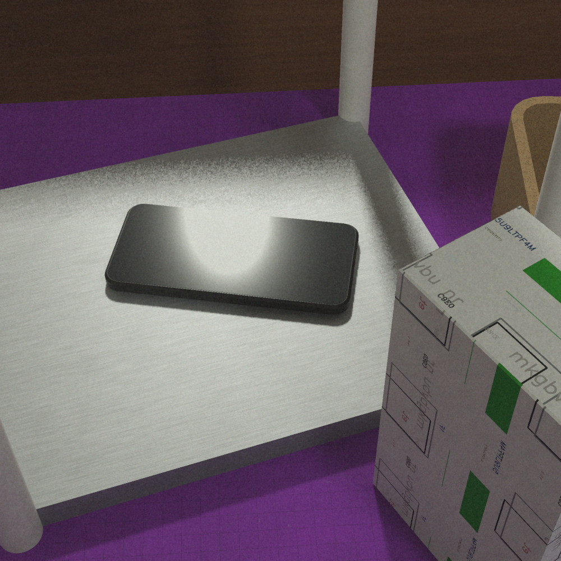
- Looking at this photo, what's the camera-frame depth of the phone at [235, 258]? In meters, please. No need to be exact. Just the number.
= 0.56
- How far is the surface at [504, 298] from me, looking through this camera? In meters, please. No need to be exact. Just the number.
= 0.36
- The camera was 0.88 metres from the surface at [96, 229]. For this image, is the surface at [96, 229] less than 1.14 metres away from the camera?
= yep
